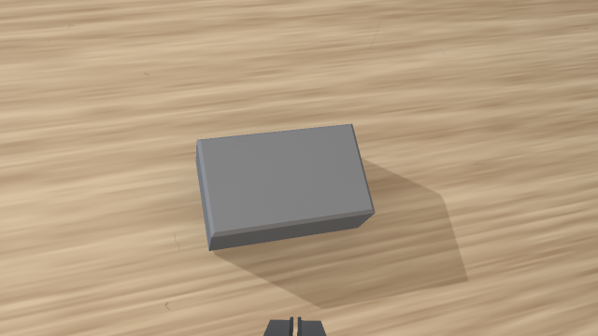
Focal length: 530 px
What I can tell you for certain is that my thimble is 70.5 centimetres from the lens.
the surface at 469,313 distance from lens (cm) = 21.2
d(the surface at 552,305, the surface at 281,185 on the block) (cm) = 12.7
